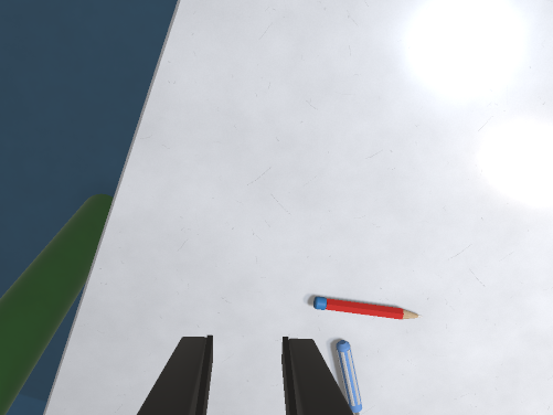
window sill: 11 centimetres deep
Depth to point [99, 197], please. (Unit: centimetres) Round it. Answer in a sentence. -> I'd say 101 centimetres.
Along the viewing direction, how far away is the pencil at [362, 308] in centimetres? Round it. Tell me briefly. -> Roughly 38 centimetres from the viewpoint.
